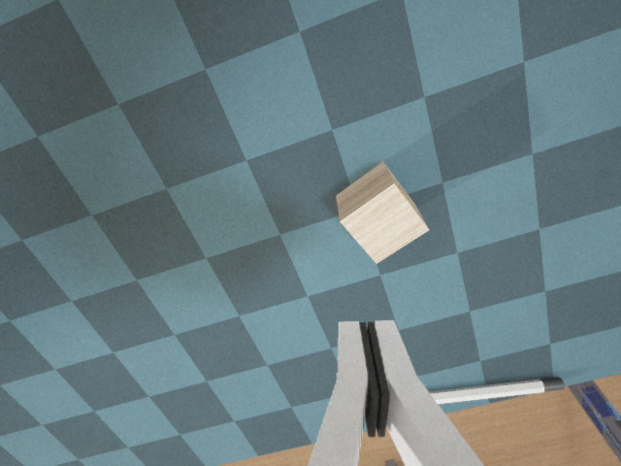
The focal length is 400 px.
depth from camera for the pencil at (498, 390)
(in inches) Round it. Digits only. 11
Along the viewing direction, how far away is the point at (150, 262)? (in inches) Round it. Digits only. 10
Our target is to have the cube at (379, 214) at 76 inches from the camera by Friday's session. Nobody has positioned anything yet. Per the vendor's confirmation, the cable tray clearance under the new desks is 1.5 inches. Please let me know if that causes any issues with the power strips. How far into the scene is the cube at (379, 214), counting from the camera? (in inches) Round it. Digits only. 8
